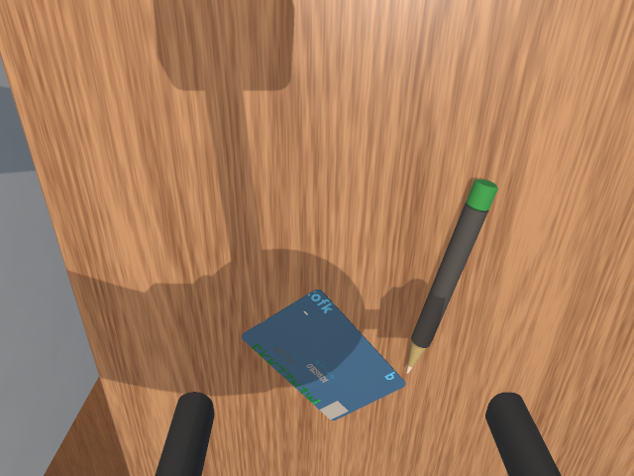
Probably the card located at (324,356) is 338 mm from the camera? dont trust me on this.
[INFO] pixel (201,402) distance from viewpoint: 141 mm.
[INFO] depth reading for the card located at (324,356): 252 mm.
